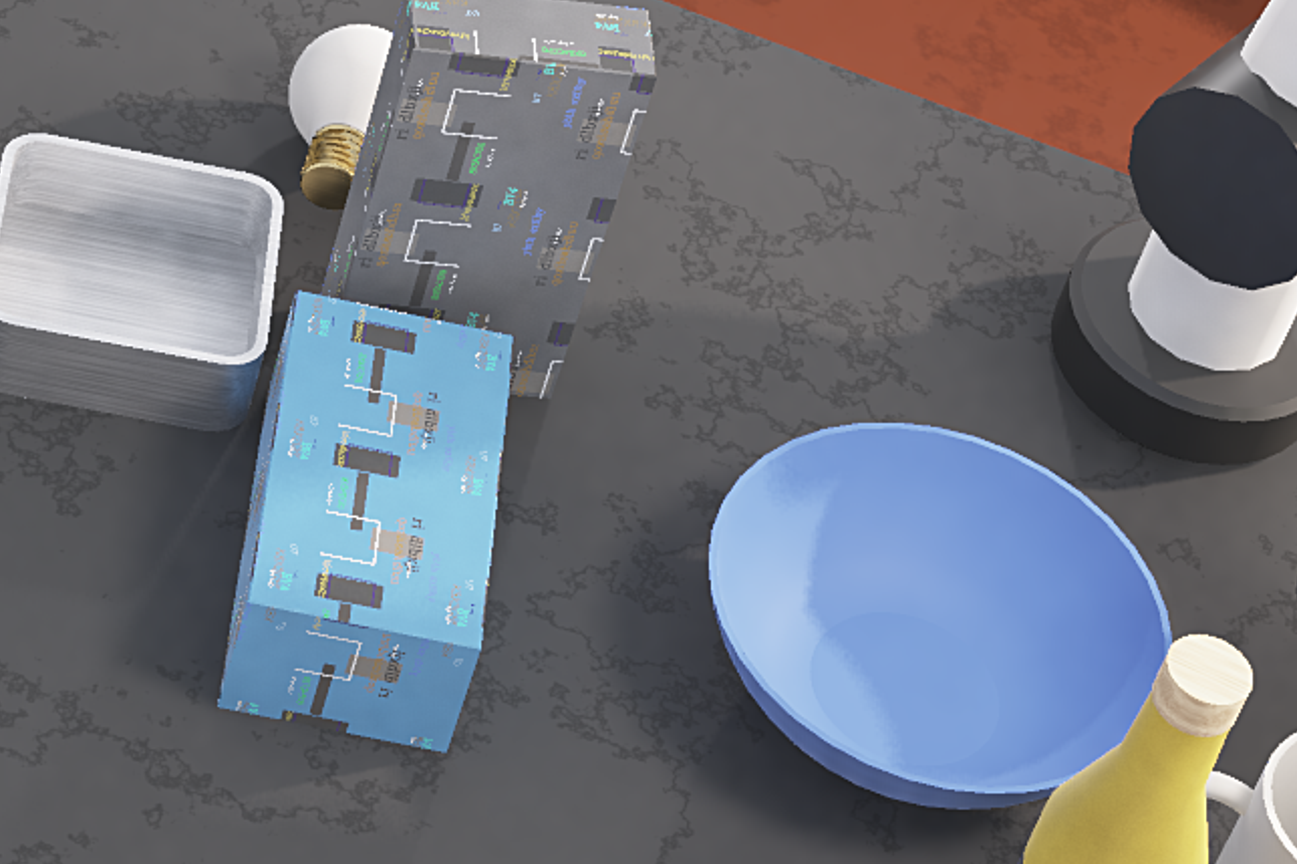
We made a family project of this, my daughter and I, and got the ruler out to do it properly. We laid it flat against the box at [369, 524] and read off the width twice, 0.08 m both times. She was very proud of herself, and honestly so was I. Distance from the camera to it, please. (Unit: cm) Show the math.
Physical size ≈ 8.0 cm (your figure)
Opposite edges: (250, 502), (493, 541)
Apparent size = √((493 - 250)² + (541 - 502)²) = 246 px
Focal length ≈ 4760 px
Depth = focal length × physical size / apparent size = 4760 × 8.0 / 246 = 154.8 cm
